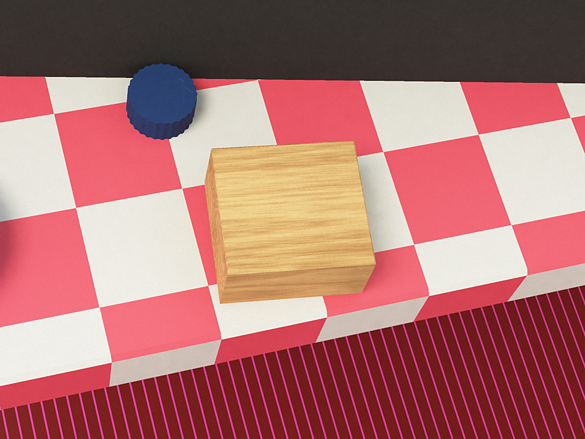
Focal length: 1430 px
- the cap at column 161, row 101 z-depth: 0.51 m
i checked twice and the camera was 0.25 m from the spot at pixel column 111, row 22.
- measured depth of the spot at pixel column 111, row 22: 0.25 m
